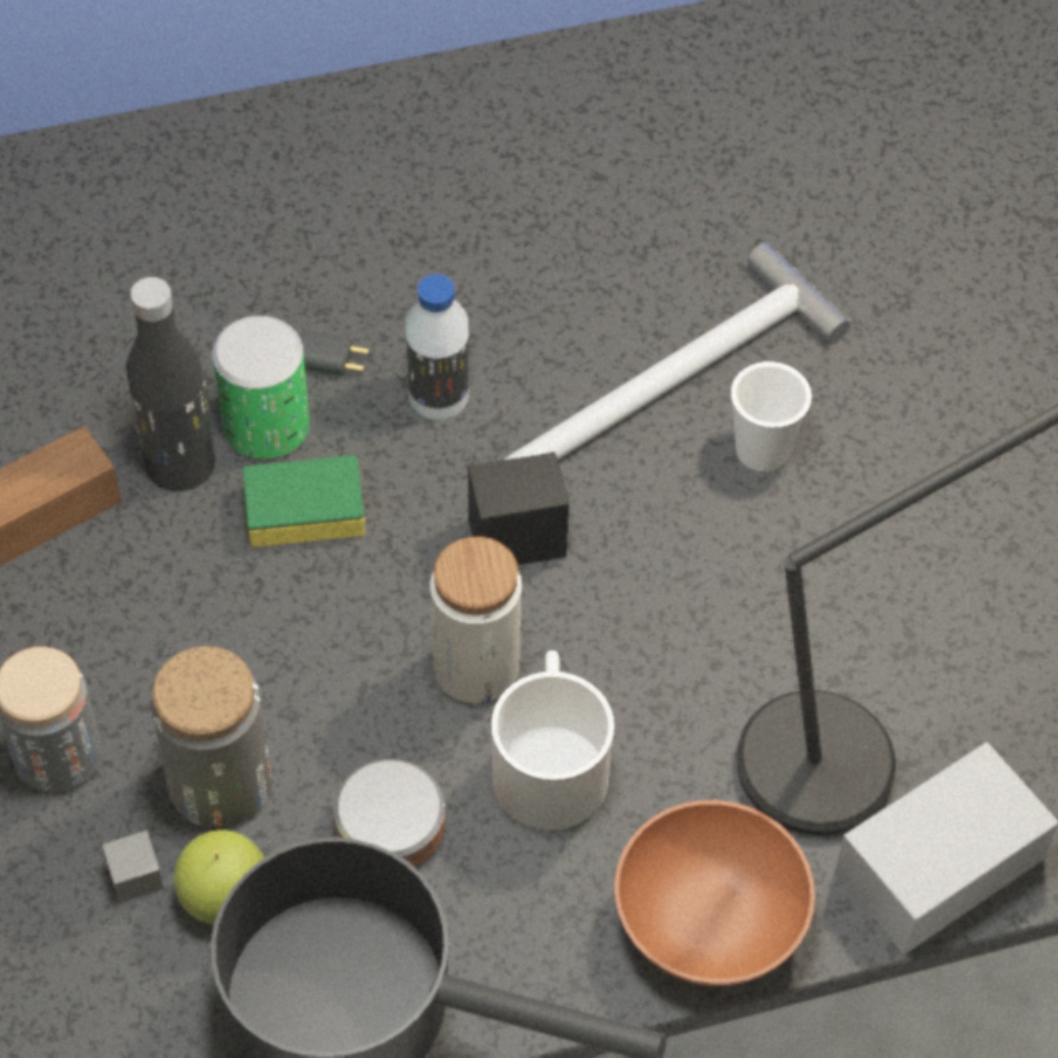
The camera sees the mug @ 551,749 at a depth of 2.03 metres.
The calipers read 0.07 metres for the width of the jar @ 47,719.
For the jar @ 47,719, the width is 0.07 metres.
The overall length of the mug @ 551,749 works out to 0.15 metres.
